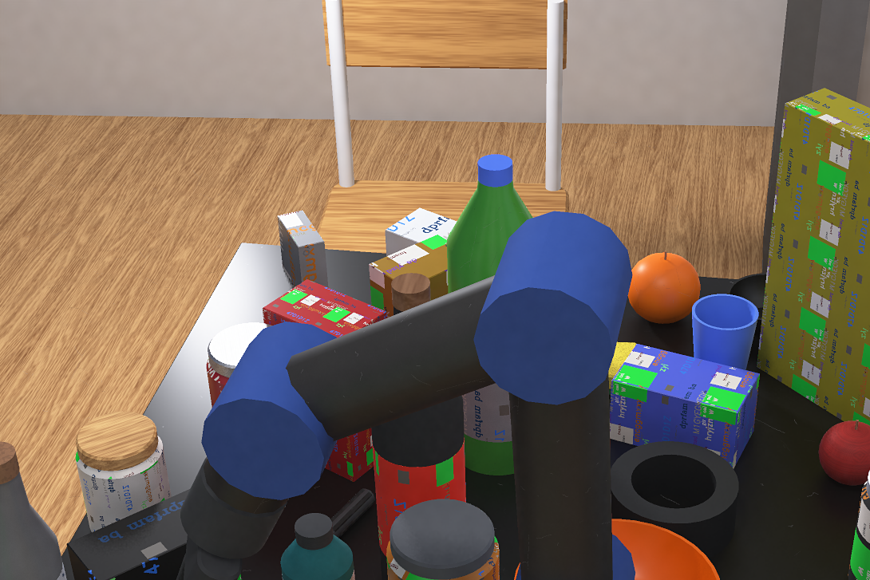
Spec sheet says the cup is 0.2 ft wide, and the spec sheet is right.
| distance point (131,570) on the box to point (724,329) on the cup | 2 ft |
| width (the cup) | 0.2 ft |
